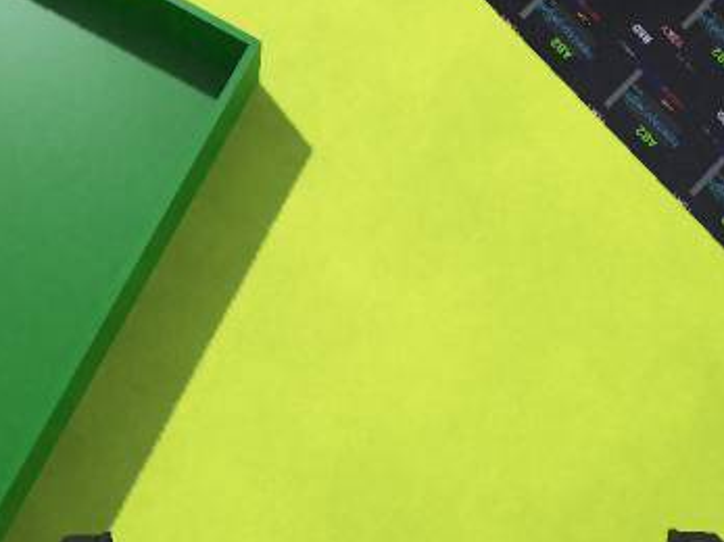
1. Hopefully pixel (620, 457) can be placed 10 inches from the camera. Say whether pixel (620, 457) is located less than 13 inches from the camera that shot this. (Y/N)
Y.
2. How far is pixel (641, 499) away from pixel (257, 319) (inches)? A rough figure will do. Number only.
5
